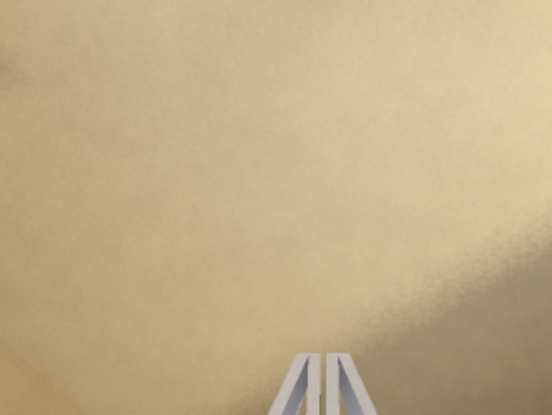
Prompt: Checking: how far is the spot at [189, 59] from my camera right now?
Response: Roughly 13.5cm.

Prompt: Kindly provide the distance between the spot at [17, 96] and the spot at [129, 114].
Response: Around 1.9cm.

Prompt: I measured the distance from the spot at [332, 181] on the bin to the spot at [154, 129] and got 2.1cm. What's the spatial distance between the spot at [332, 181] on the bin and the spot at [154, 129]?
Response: I get 2.1cm.

